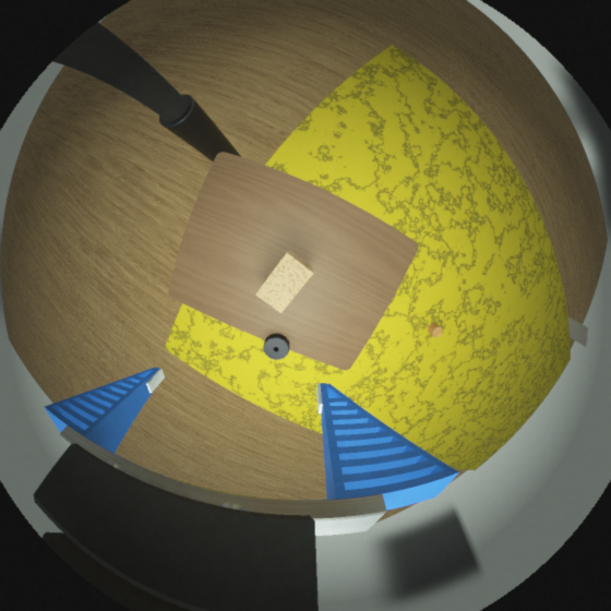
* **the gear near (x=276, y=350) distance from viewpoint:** 45 cm
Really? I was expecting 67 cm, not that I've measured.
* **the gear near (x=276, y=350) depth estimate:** 45 cm
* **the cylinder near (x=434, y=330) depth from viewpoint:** 44 cm
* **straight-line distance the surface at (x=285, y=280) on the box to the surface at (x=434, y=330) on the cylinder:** 36 cm
